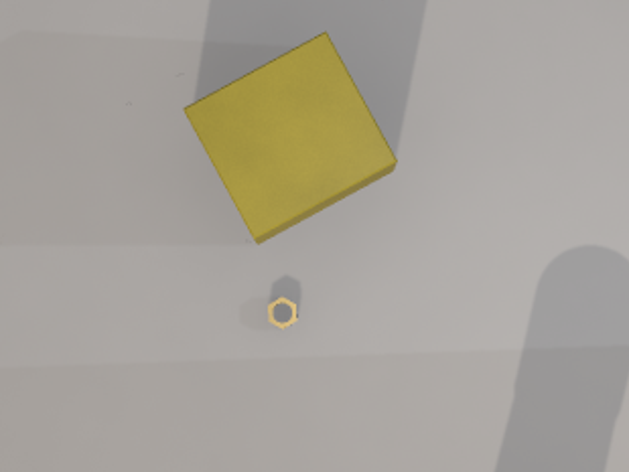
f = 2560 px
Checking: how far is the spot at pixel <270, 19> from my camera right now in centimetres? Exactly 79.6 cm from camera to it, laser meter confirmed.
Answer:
The spot at pixel <270, 19> has a depth from the camera of 79.6 centimetres.
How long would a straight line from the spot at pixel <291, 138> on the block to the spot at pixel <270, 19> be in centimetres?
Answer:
The distance from the spot at pixel <291, 138> on the block to the spot at pixel <270, 19> is 6.2 centimetres.
